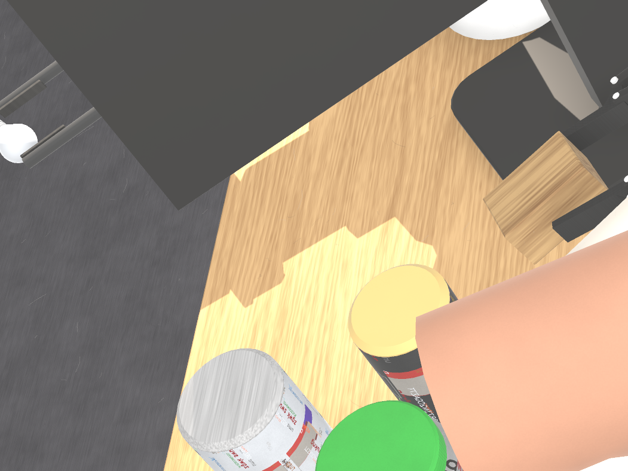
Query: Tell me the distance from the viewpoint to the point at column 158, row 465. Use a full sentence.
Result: Relative to the camera, the point at column 158, row 465 sits at a depth of 2515 mm.
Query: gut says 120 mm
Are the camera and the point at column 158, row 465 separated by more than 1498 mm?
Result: yes
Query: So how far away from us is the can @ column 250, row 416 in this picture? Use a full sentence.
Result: In camera coordinates, the can @ column 250, row 416 has a depth of 1148 mm.
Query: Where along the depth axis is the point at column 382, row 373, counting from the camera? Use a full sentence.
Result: The point at column 382, row 373 is at a depth of 1143 mm.
